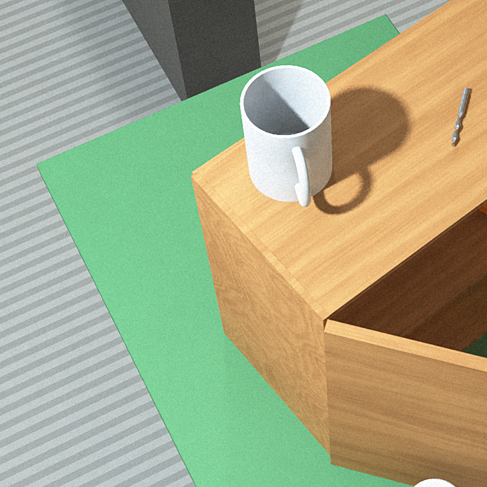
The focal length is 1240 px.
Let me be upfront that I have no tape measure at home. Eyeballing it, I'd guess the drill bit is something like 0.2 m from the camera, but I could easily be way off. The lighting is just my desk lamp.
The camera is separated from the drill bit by 1.3 m.
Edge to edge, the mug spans 0.08 m.
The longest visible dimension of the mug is 0.14 m.
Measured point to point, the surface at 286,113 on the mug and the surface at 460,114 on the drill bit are 0.18 m apart.
